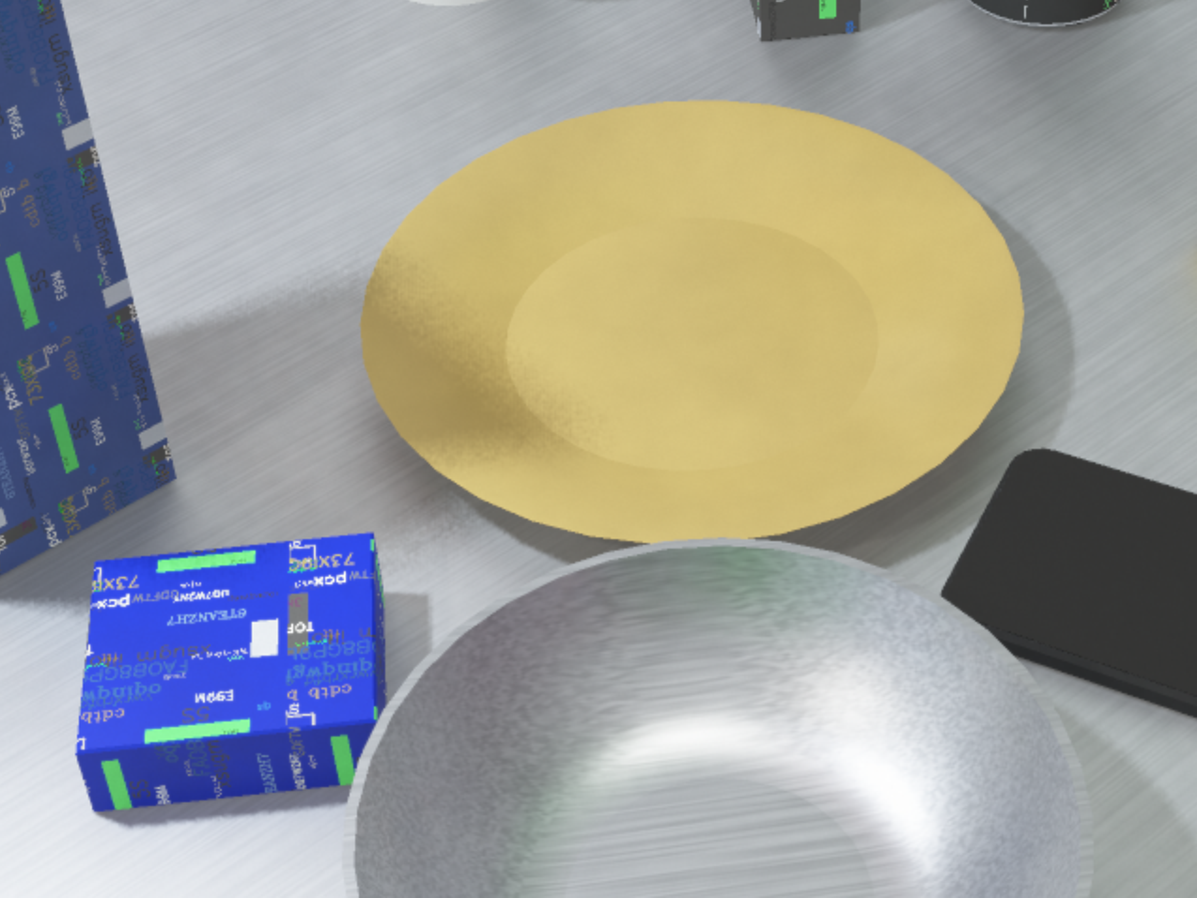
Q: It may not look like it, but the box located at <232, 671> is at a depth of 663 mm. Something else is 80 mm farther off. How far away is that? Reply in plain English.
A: That would be 743 mm.
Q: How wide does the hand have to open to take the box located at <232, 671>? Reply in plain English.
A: 82 mm
